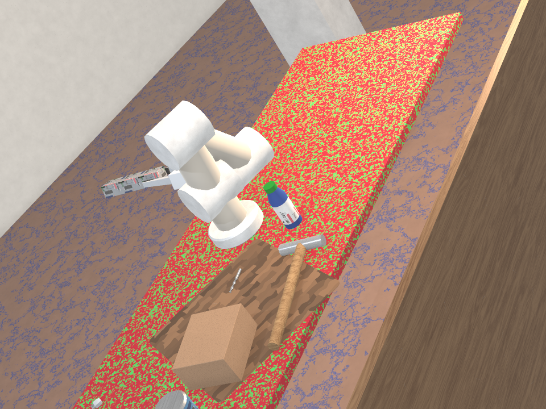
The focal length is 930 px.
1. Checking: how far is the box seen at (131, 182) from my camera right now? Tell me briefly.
Maybe 8.3 feet.
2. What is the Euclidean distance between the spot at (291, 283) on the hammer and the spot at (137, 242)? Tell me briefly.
7.7 feet or so.
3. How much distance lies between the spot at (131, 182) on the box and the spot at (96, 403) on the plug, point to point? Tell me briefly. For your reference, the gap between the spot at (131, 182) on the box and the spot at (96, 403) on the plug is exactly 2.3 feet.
That's given as 2.3 feet.
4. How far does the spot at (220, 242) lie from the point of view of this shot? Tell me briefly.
7.5 feet.
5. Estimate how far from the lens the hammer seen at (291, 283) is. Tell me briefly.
That's 6.6 feet.
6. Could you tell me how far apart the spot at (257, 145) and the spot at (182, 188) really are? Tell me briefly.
It comes to 0.8 feet.
